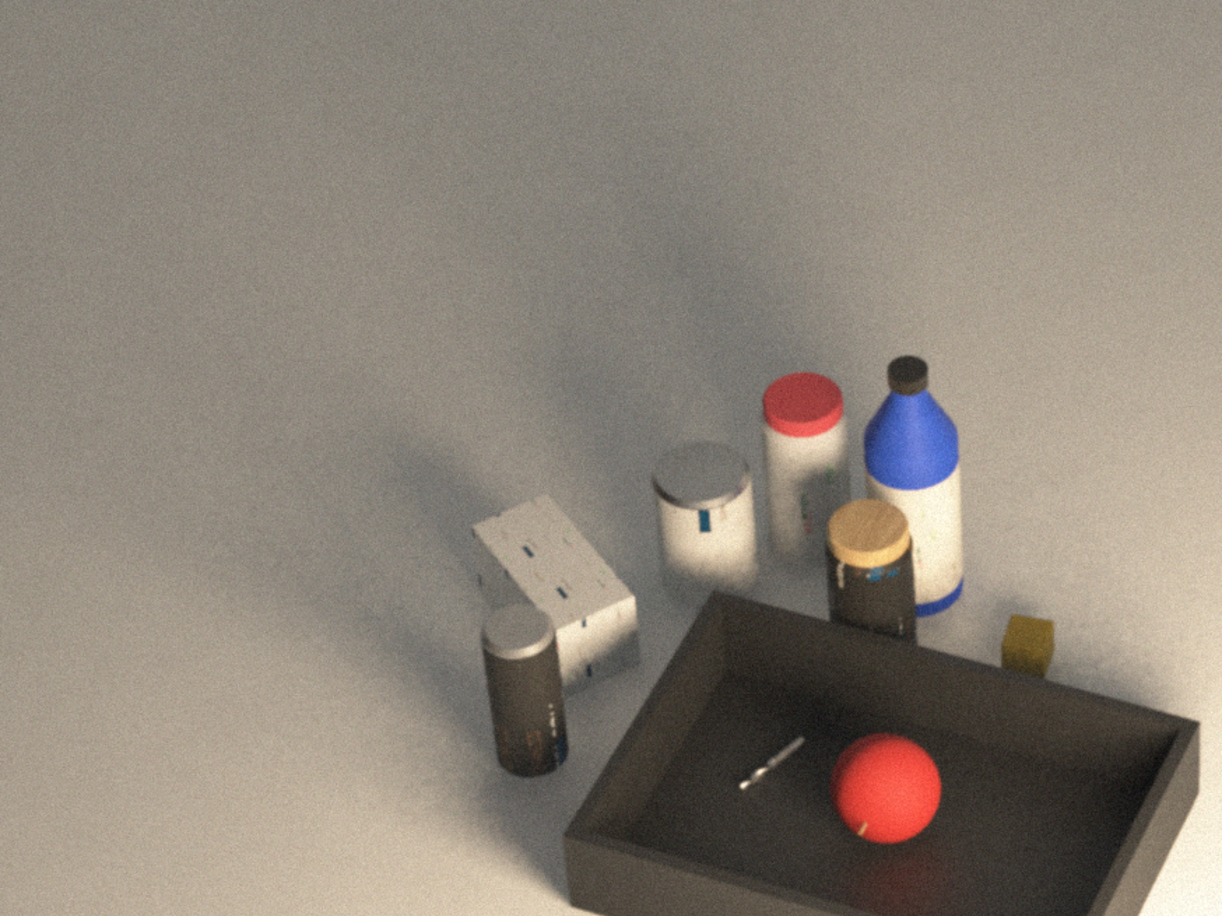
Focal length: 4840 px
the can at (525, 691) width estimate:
0.05 m
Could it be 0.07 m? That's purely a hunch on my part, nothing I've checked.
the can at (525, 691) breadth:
0.05 m
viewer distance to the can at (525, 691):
3.45 m
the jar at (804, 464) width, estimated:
0.06 m
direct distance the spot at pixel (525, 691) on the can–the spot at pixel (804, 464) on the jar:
0.29 m
